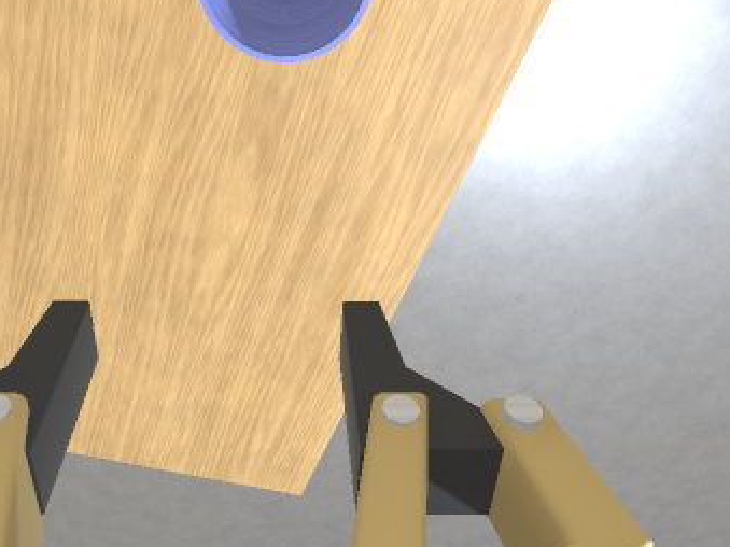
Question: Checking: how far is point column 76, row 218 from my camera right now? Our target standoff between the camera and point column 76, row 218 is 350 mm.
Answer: approximately 459 mm

